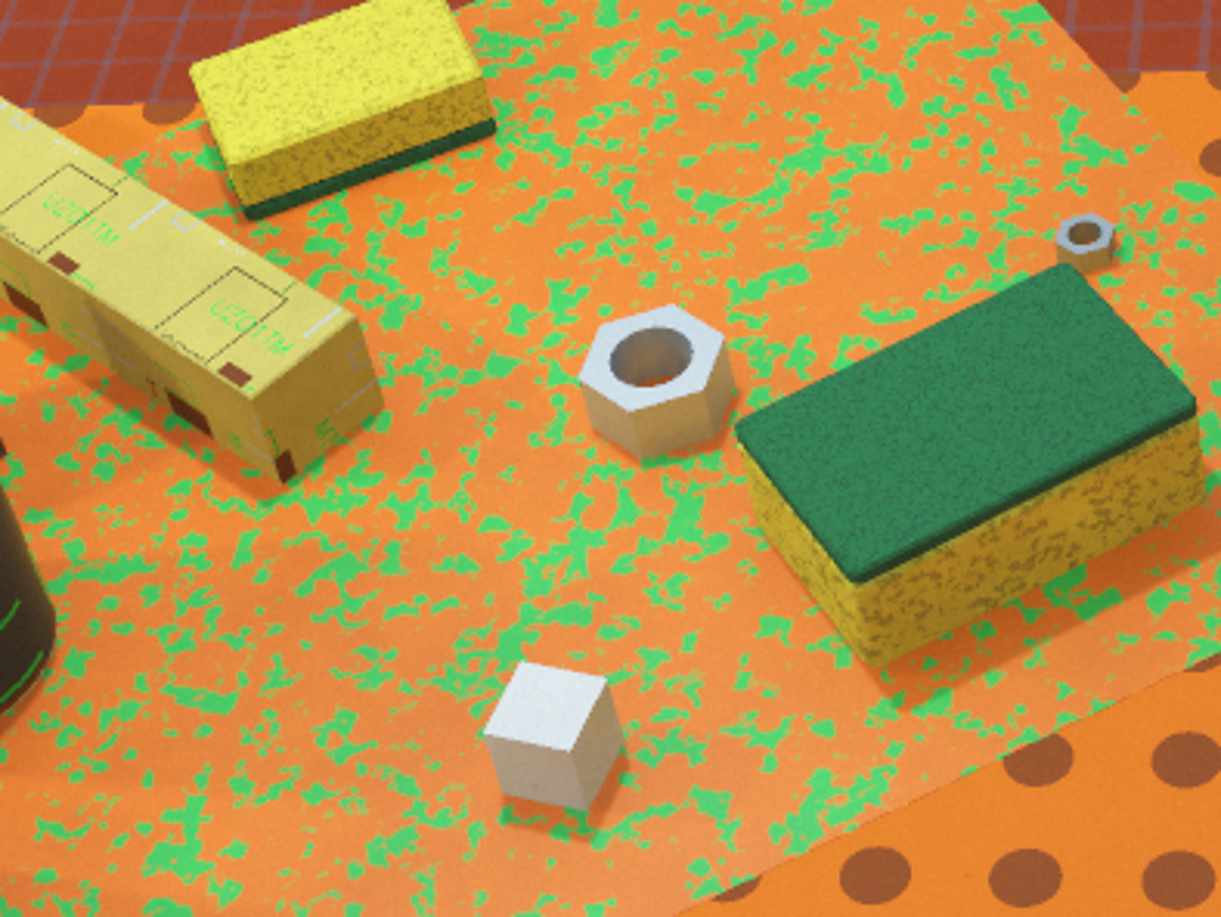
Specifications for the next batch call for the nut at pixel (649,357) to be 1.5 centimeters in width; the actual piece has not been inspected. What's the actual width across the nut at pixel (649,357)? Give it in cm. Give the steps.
Distance from the camera ≈ 108.8 cm
Endpoints: (587, 401), (730, 360)
Size in pixels = √((730 - 587)² + (401 - 360)²) = 149 px
Focal length ≈ 3770 px
Physical size = distance from the camera · size in pixels / focal length = 108.8 · 149 / 3770 = 4.3 cm
